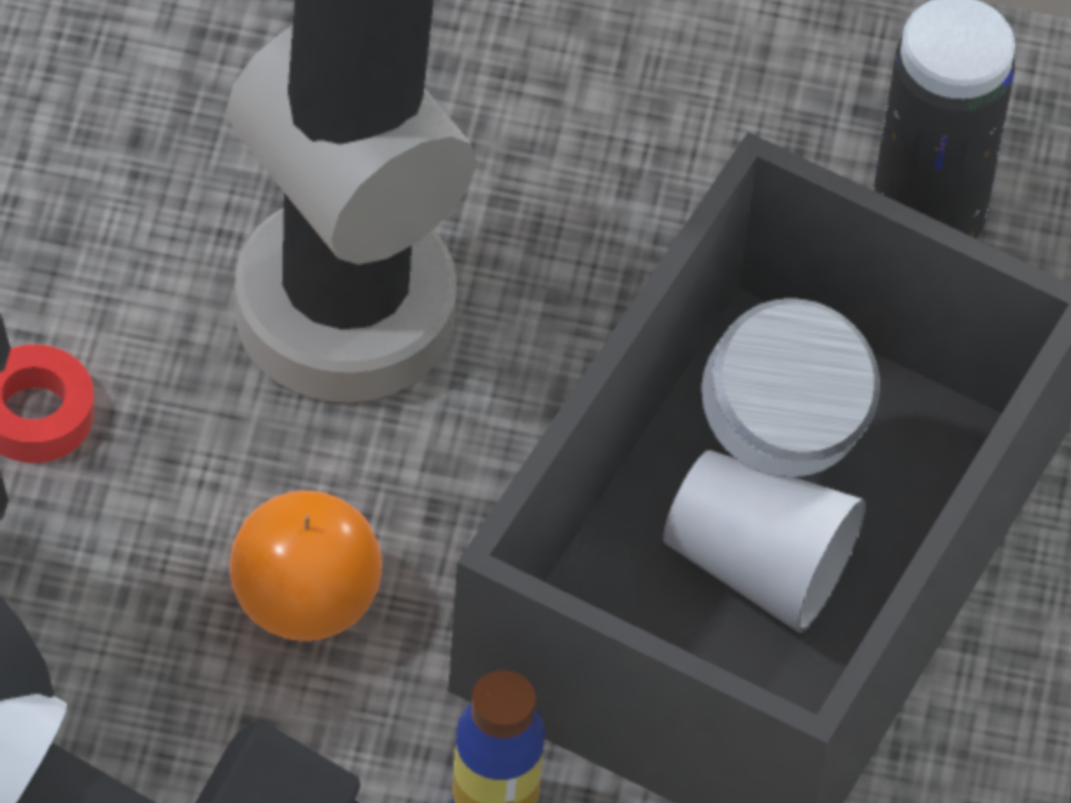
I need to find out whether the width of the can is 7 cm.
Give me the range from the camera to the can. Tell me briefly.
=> 284 cm, roughly.
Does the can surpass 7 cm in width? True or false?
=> True.
